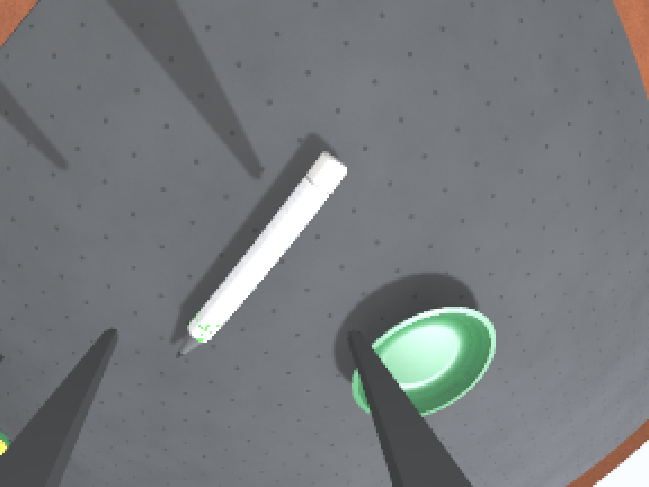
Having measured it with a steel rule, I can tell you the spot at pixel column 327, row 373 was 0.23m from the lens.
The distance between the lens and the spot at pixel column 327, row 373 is 0.23m.
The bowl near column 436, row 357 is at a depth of 0.231m.
